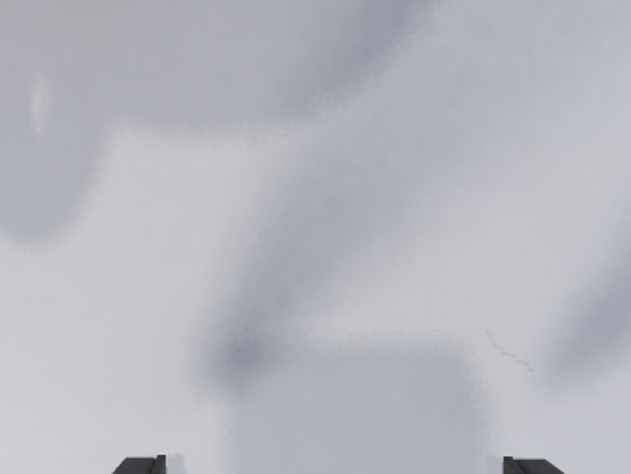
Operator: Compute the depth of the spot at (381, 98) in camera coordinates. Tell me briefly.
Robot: Approximately 98 mm.
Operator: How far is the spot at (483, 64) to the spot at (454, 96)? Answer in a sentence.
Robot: It's about 6 mm.
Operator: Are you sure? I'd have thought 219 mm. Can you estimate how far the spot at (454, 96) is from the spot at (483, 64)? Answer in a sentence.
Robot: It's about 6 mm.
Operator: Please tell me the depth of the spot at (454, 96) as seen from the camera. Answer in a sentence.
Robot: The spot at (454, 96) sits about 99 mm away.
